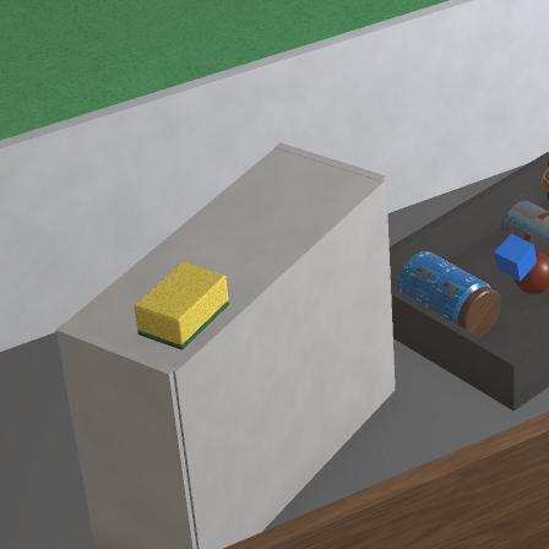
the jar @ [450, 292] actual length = 0.14 metres.
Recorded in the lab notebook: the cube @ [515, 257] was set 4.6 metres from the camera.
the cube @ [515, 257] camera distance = 4.6 metres.
